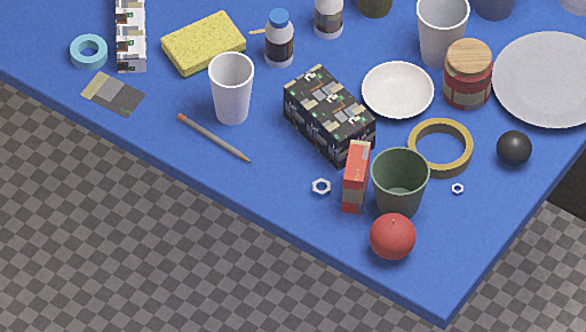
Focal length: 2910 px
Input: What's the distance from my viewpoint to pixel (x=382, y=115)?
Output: Around 14.3 feet.
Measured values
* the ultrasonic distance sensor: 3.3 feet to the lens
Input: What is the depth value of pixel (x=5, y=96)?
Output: Around 18 feet.
